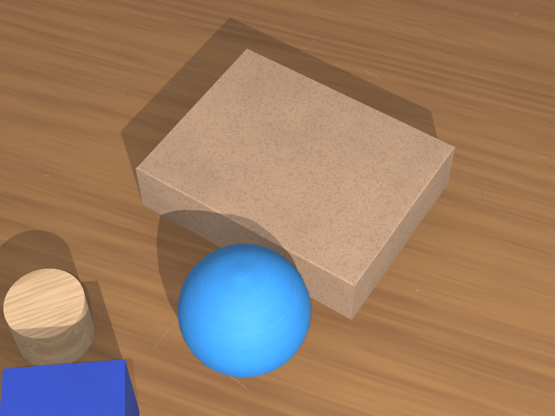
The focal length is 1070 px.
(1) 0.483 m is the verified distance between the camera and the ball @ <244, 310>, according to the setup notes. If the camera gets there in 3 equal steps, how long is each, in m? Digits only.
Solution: 0.161
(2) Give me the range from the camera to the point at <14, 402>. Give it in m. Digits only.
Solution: 0.465
